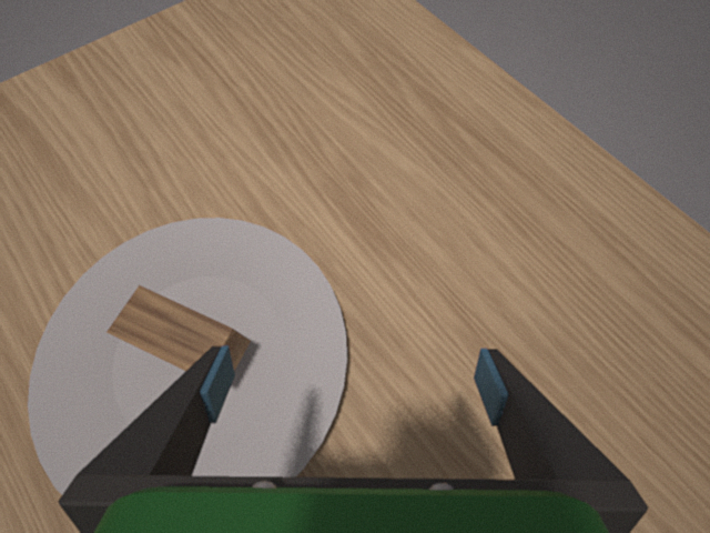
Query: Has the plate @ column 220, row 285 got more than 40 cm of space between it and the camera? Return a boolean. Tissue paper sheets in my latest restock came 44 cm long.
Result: False
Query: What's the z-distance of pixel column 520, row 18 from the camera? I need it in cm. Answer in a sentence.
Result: The distance from the camera to pixel column 520, row 18 is 168 cm.
